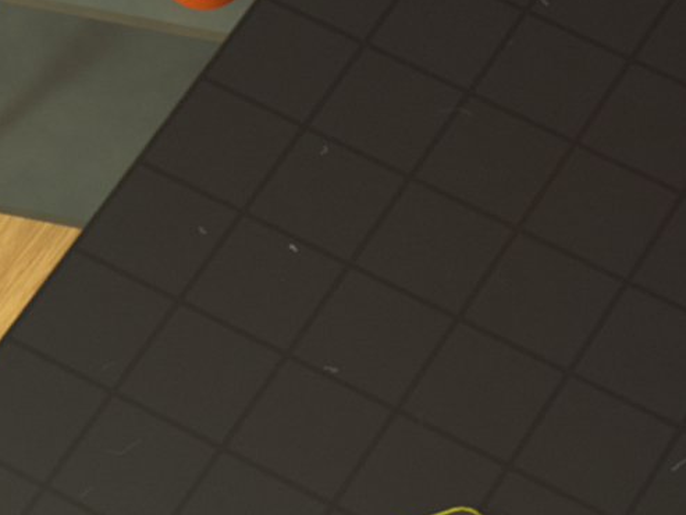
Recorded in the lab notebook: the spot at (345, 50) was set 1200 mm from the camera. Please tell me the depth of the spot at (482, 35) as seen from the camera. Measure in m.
1.2 meters
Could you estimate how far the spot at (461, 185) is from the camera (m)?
1.17 meters
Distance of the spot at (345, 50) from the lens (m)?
1.2 meters
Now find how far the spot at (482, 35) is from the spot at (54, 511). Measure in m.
0.23 meters
